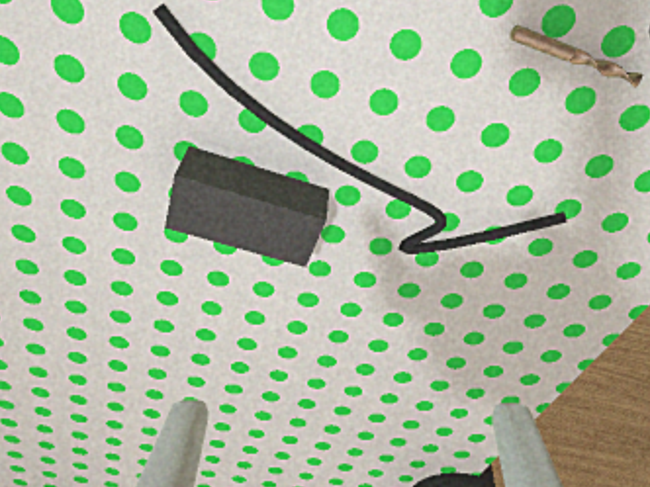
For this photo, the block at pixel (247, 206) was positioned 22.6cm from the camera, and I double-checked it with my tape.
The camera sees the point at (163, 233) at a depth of 27.1cm.
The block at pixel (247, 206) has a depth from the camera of 22.6cm.
